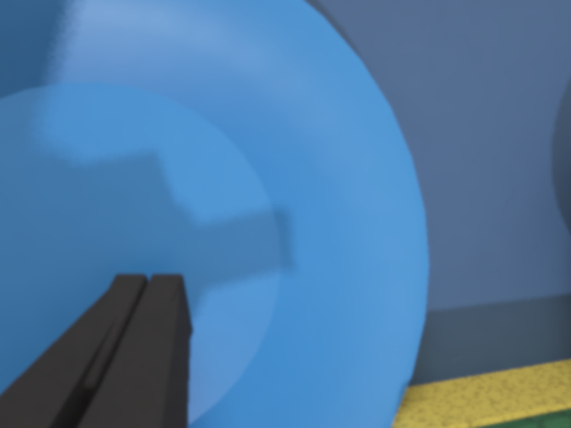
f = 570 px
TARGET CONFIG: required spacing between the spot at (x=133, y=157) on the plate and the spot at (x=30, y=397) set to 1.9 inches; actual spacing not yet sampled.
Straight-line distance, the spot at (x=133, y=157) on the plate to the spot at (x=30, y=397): 2.3 inches.
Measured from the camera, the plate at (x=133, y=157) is 5.4 inches away.
